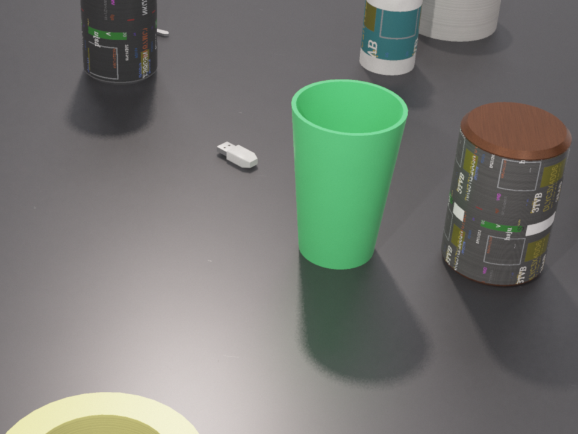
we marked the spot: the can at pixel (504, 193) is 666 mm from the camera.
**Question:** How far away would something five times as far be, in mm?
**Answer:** 3330

